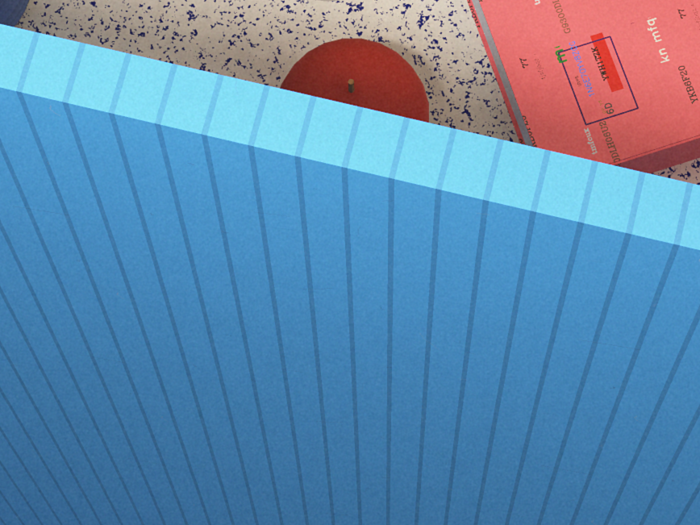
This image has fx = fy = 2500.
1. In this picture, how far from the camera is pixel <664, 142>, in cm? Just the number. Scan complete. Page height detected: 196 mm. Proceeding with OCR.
109.3
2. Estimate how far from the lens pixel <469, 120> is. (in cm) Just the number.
113
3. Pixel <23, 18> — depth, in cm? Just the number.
114.8
